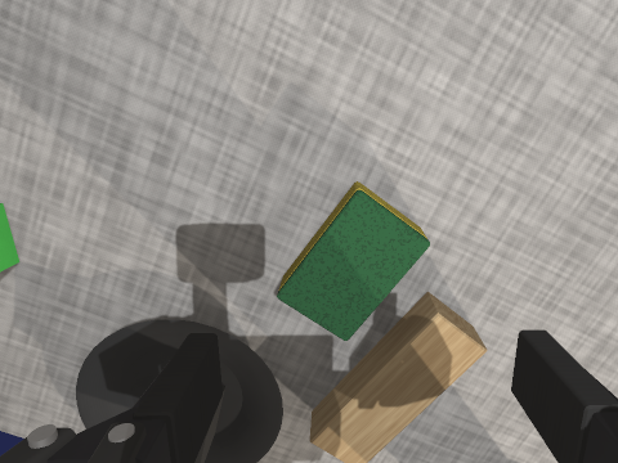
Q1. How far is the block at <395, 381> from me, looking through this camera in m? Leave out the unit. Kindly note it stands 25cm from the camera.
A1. 0.25

